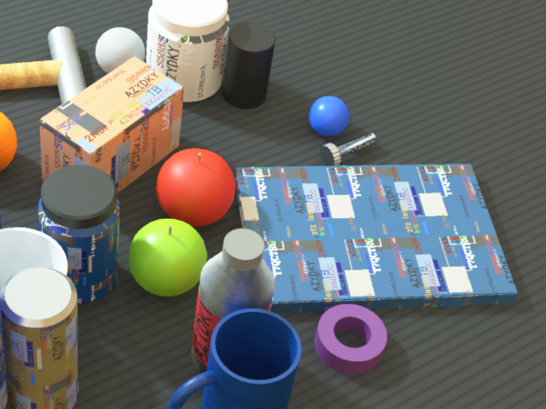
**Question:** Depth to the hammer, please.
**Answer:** 107.3 cm

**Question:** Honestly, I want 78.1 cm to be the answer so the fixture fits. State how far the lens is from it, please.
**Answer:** 107.3 cm

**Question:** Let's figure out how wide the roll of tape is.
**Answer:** 5.8 cm

